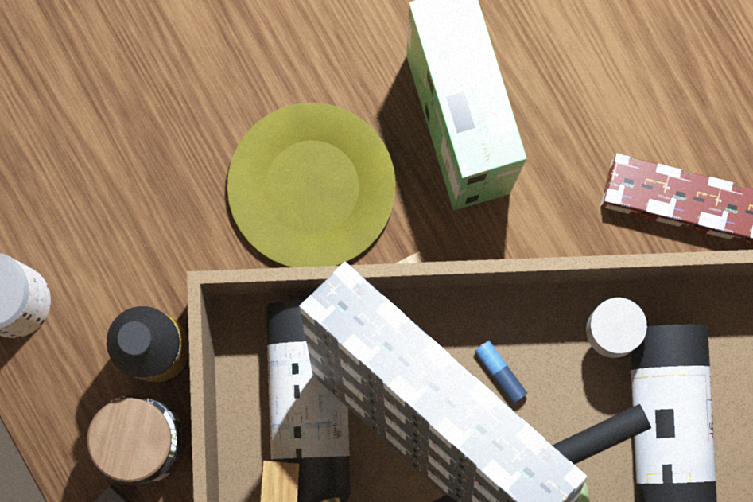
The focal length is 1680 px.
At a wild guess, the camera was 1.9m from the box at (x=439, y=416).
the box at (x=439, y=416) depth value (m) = 1.39
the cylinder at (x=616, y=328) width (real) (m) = 0.06
